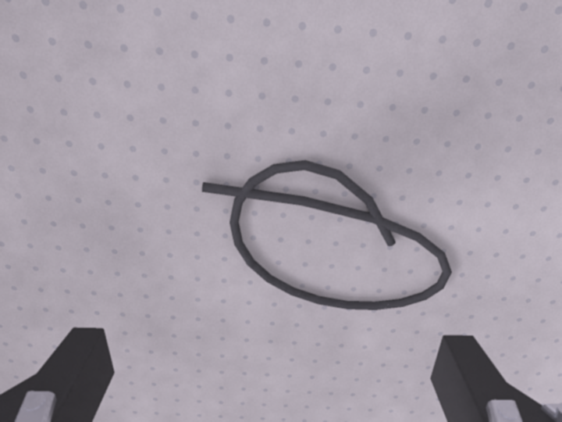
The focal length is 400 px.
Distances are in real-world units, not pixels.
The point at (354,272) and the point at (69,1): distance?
158 mm

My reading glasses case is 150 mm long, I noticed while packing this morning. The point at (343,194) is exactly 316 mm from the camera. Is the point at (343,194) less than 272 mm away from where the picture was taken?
no

